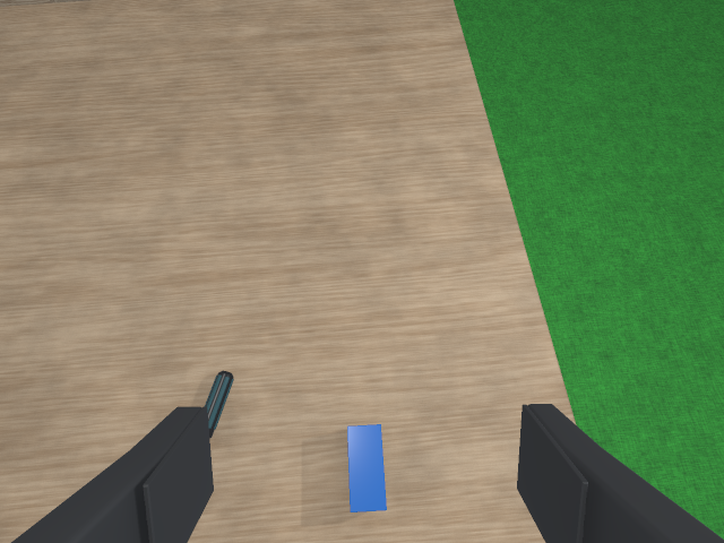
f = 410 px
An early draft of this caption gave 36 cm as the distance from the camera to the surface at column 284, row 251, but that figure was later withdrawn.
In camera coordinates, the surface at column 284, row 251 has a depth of 45 cm.
